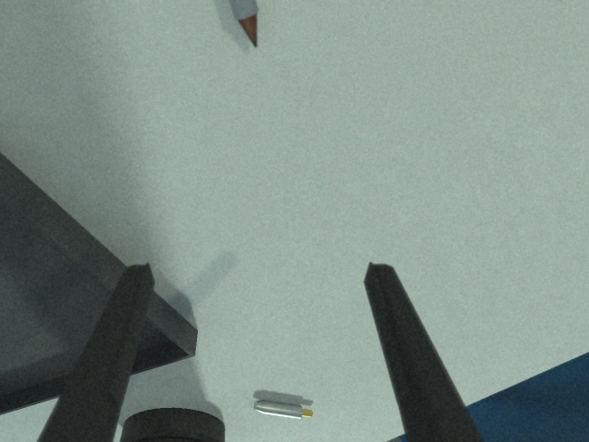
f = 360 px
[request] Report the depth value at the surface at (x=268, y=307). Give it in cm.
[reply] 21.3 centimetres
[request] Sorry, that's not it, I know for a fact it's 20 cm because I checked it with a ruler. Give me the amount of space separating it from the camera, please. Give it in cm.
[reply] 20 centimetres
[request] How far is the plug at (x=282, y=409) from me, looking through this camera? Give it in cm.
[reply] 27.3 centimetres
